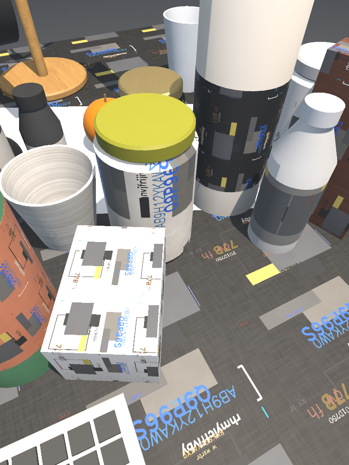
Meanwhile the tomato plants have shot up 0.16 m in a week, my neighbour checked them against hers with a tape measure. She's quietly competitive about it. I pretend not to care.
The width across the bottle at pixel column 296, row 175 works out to 0.06 m.
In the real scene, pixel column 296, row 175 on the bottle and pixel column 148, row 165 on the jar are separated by 0.13 m, point to point.
